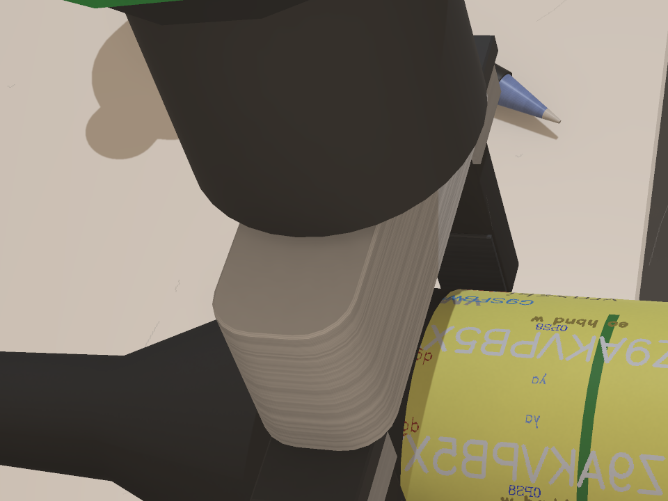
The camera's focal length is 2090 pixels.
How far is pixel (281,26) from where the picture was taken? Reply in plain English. Close to 0.354 m.
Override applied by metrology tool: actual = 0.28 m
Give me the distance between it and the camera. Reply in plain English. The depth is 0.28 m.
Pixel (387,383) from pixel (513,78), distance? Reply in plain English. Straight line: 0.494 m.
